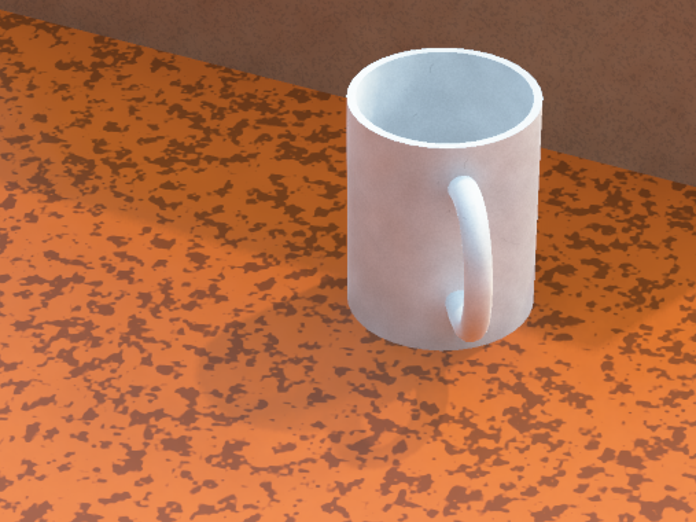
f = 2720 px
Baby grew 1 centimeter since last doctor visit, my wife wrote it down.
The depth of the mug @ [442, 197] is 94.8 centimeters.
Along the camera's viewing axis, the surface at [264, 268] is 102.8 centimeters out.
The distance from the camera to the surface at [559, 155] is 109.4 centimeters.
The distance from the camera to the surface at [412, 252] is 96.3 centimeters.
